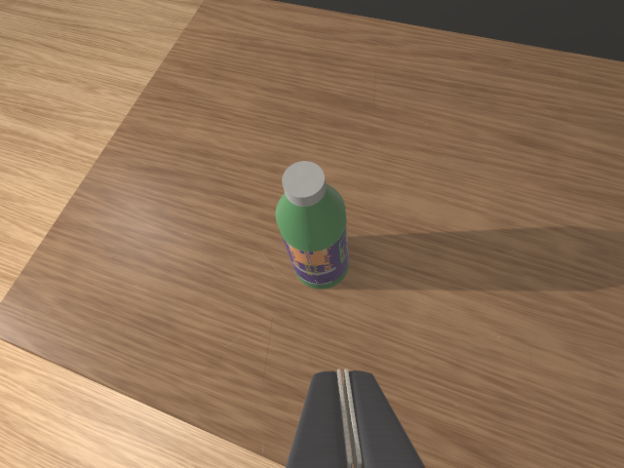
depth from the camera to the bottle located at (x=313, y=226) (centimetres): 33
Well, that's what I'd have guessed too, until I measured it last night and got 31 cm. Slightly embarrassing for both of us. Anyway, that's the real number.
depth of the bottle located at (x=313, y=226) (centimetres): 31
